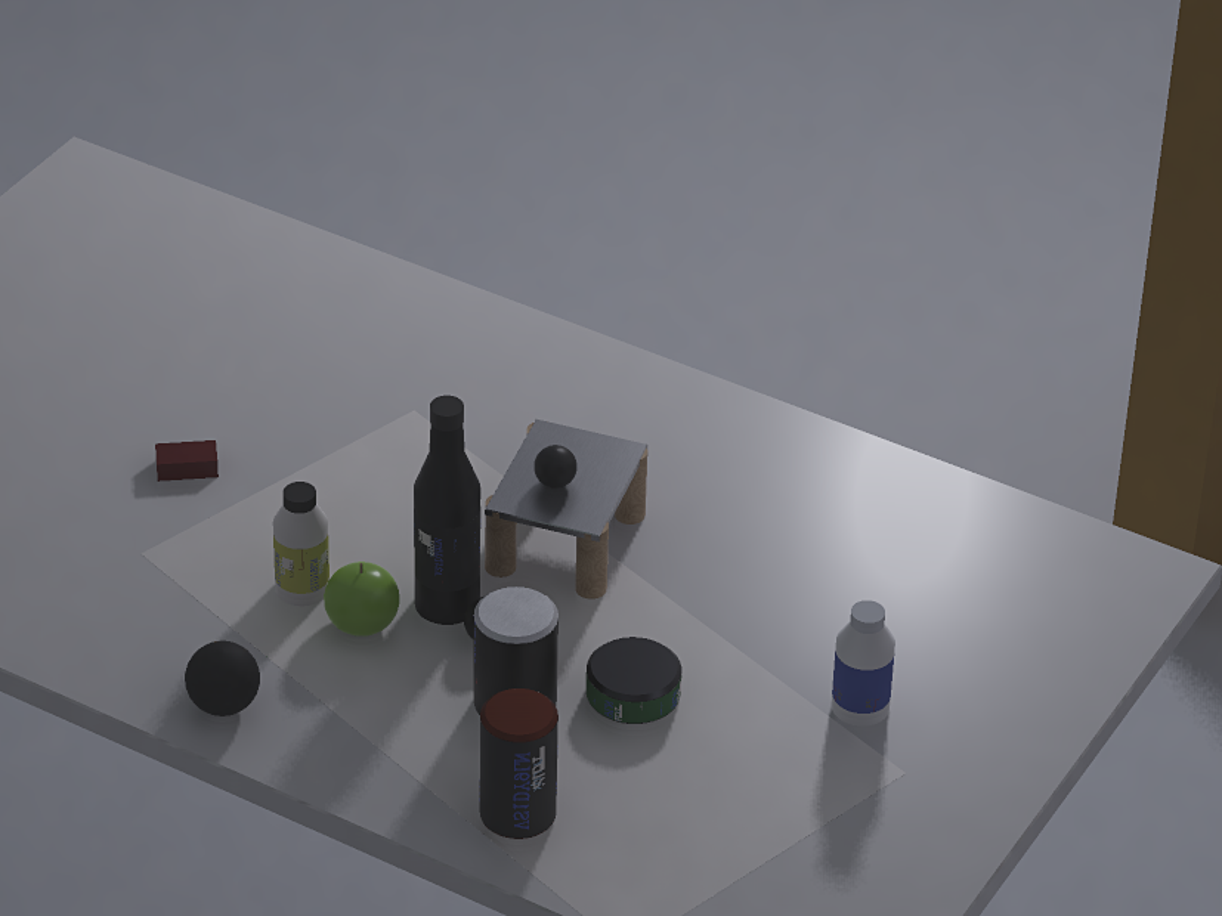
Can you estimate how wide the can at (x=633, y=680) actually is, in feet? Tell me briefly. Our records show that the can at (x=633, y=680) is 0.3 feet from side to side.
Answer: 0.3 feet
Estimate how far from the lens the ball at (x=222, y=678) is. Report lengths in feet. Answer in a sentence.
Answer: The depth is 13.2 feet.
